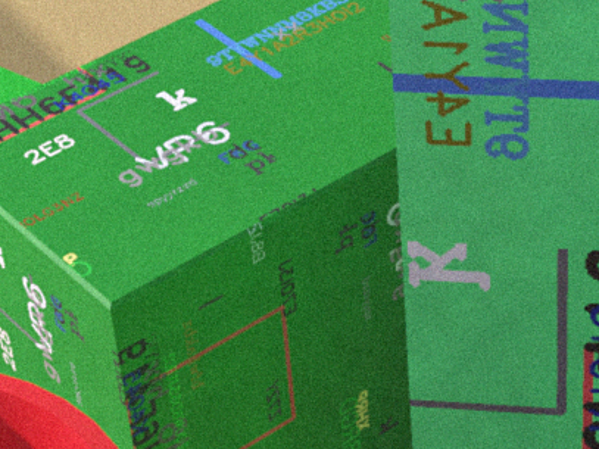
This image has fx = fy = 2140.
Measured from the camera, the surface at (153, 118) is 401mm away.
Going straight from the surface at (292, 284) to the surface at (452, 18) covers 161mm.
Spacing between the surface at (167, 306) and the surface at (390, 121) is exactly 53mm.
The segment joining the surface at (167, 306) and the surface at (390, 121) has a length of 53mm.
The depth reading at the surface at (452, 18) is 211mm.
